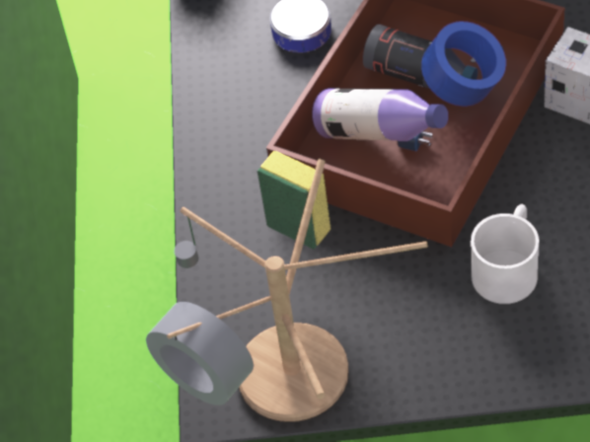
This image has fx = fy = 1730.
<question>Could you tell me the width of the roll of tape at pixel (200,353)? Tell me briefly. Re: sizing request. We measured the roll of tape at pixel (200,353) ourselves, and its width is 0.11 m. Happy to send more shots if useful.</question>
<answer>0.11 m</answer>
